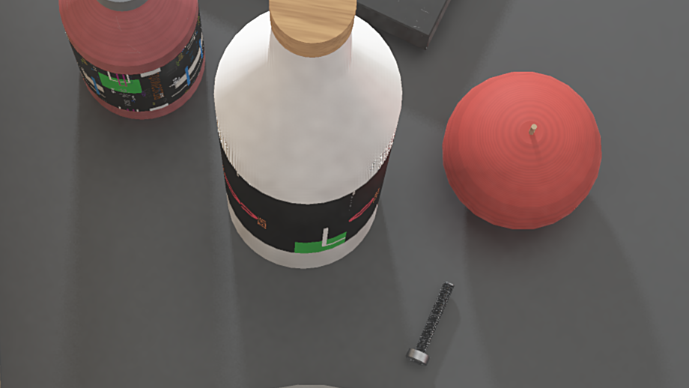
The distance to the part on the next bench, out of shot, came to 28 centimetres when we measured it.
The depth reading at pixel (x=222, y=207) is 92 centimetres.
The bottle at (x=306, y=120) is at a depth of 70 centimetres.
